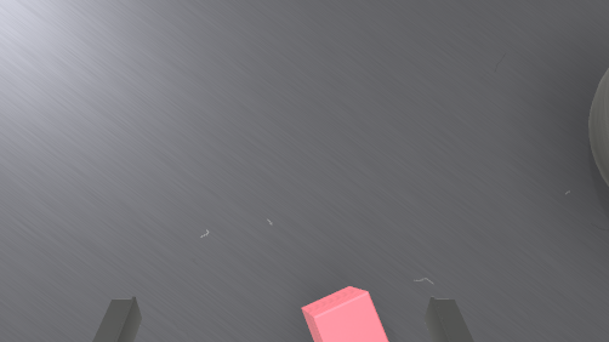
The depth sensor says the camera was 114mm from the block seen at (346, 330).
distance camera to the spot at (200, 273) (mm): 126
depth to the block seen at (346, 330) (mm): 114
